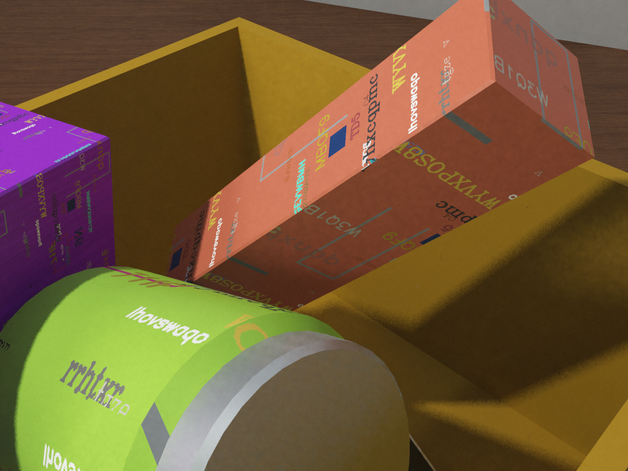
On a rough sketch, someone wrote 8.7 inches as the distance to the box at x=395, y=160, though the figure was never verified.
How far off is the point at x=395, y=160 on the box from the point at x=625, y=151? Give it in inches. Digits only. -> 84.8
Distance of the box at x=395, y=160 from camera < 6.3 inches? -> no
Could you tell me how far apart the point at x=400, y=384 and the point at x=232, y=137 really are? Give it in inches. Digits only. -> 7.3
